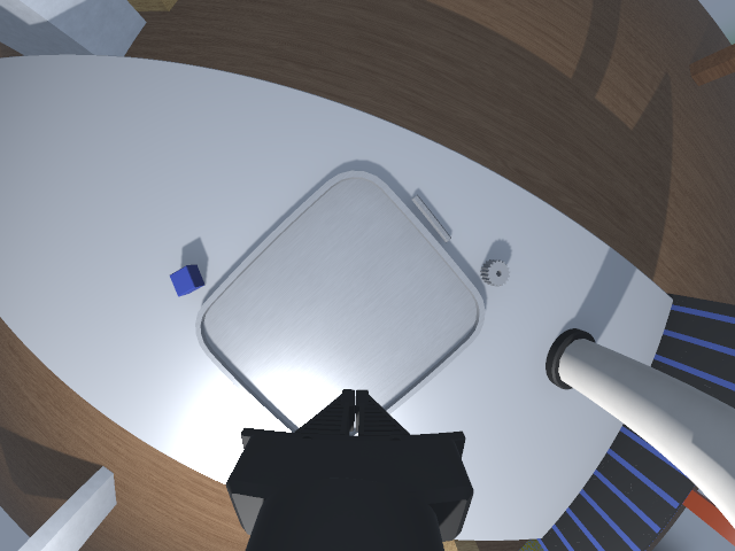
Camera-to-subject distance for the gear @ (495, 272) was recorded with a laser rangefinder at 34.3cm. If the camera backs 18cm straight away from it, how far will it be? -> 52.3cm
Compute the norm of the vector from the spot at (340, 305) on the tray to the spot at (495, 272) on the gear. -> 18.6cm
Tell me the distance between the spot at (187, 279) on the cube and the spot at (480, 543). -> 183.6cm
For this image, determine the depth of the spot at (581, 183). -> 100.6cm
